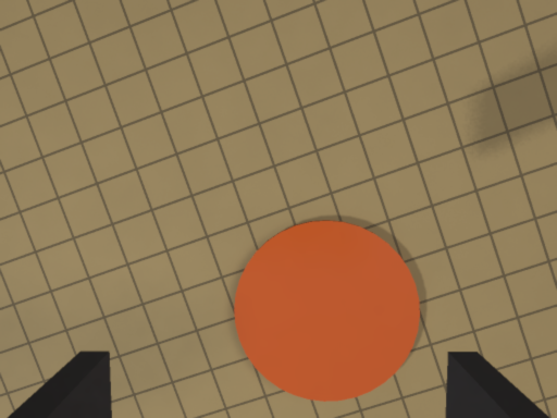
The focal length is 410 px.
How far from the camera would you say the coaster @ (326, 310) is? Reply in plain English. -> Its depth is about 20.8 cm.
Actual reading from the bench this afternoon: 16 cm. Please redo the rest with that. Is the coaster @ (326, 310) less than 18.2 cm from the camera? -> Yes.
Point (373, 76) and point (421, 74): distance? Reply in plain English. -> Straight line: 1.8 cm.
